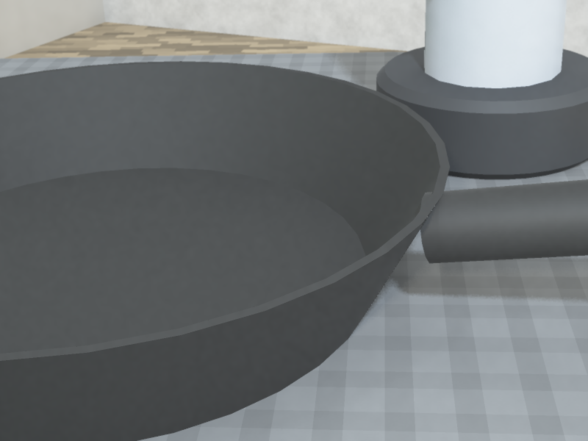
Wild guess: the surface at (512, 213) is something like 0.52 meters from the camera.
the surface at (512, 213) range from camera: 0.26 meters
